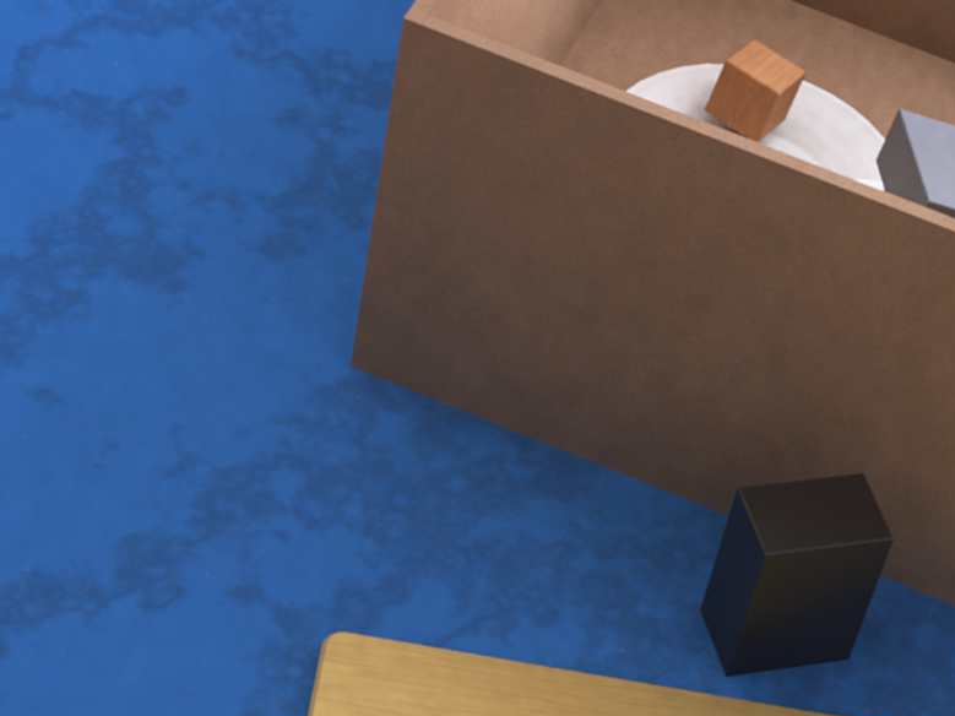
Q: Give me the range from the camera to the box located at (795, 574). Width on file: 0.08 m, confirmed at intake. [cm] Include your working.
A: Physical span ≈ 8.0 cm (from the question)
Edge pixels: (707, 585), (882, 564)
Span in the image = √((882 − 707)² + (585 − 564)²) = 176 px
Focal length ≈ 2860 px
Distance from the camera = focal length × physical span ÷ span in the image = 2860 × 8.0 ÷ 176 = 130.0 cm
